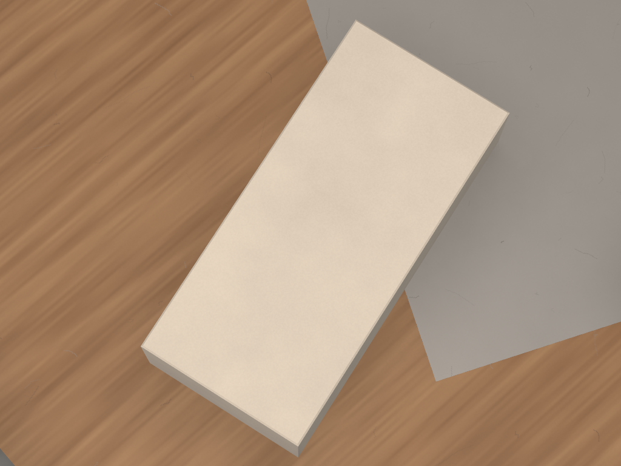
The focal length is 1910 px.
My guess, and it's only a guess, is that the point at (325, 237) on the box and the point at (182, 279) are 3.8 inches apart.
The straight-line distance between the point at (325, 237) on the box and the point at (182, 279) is 3.4 inches.
